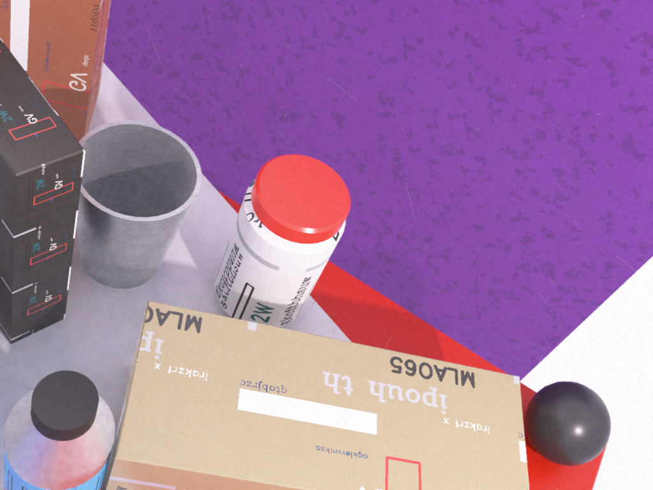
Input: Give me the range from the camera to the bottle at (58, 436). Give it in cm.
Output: 40 cm
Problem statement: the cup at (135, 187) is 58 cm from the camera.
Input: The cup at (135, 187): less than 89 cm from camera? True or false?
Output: true
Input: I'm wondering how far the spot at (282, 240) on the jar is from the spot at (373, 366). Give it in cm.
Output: 9.1 cm
